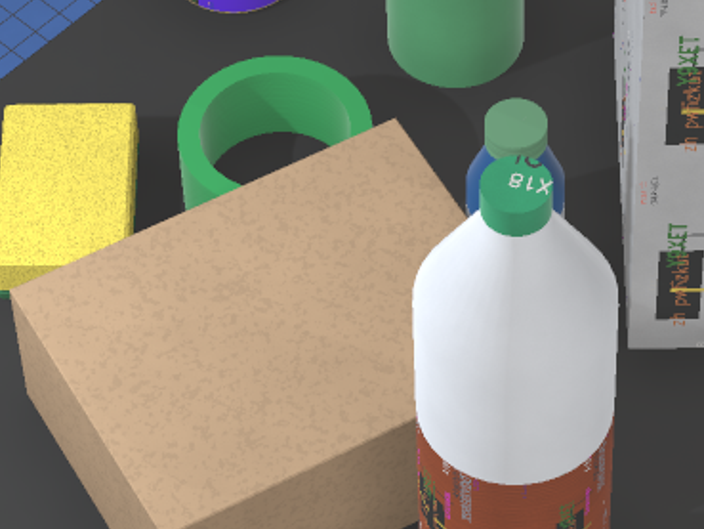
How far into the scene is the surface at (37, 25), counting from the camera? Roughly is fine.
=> About 325 centimetres from the camera.
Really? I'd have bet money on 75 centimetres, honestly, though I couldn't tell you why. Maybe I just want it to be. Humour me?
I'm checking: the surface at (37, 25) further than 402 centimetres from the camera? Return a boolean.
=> False
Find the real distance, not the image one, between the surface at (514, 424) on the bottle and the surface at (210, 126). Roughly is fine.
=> I'd say 38 centimetres.
